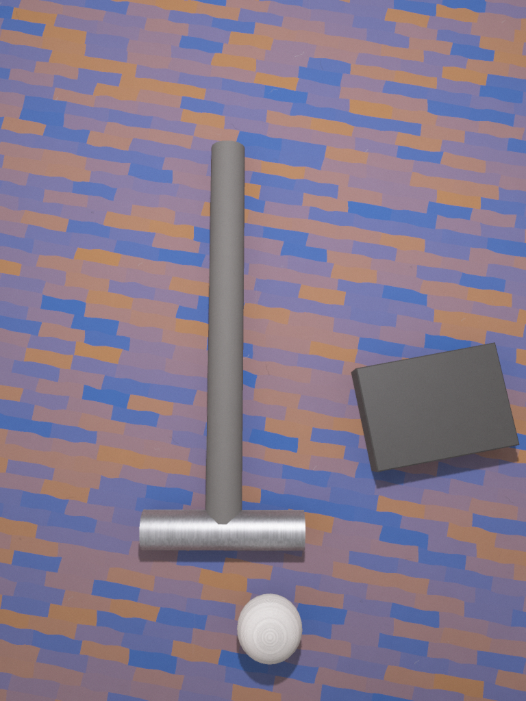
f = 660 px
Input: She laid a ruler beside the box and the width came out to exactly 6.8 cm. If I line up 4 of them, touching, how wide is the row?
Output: Going by the figure you gave, it's 27.2 cm.
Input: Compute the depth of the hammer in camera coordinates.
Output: The camera is 43.3 cm from the hammer.
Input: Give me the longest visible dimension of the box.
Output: 9.6 cm.
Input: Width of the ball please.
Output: 3.9 cm wide.
